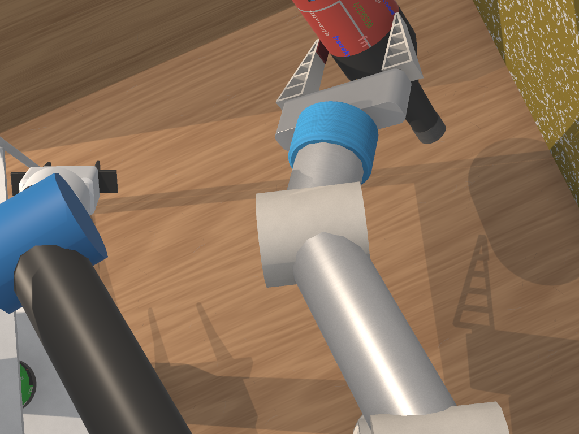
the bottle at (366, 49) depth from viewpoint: 83.6 centimetres.
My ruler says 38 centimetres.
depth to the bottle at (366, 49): 38 centimetres.
